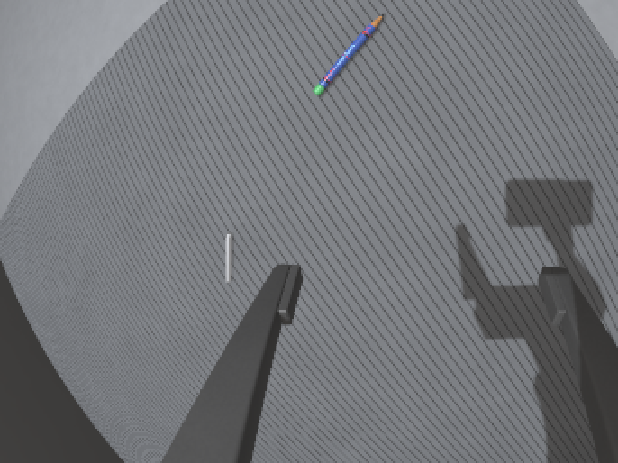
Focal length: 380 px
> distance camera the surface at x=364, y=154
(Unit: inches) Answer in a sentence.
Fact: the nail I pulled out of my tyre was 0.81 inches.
Along the camera's viewing axis, the surface at x=364, y=154 is 12.4 inches out.
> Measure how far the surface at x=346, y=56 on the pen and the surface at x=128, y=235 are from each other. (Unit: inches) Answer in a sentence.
Measured in 3D, the distance from the surface at x=346, y=56 on the pen to the surface at x=128, y=235 is 11.8 inches.
